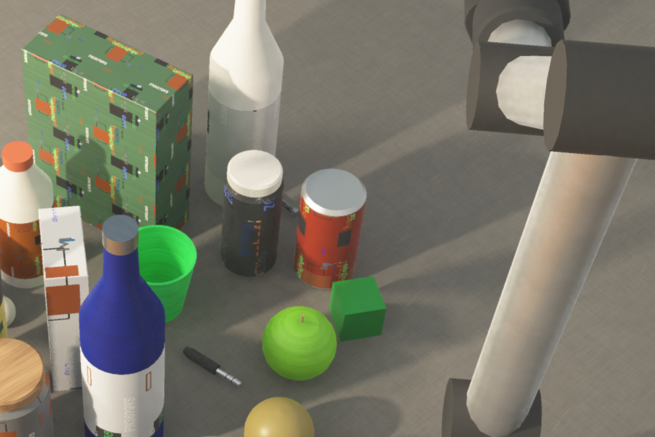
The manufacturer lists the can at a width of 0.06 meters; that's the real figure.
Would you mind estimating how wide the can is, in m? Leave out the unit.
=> 0.06
